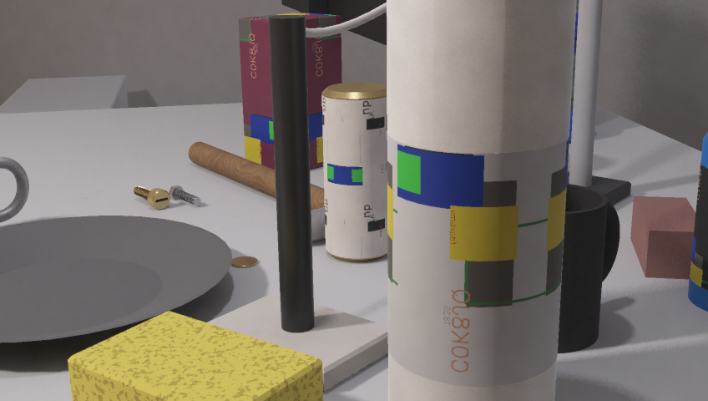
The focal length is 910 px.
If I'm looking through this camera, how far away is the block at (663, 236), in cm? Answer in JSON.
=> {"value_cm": 66.5}
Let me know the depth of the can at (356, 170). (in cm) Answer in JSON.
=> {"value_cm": 68.8}
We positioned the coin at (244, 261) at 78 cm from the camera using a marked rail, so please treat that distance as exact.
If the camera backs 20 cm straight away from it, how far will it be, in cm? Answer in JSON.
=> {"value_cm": 98}
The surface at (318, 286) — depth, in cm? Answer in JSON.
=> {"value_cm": 73.1}
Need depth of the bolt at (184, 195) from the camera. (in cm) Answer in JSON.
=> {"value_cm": 94.9}
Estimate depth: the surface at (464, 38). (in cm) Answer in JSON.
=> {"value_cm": 42.9}
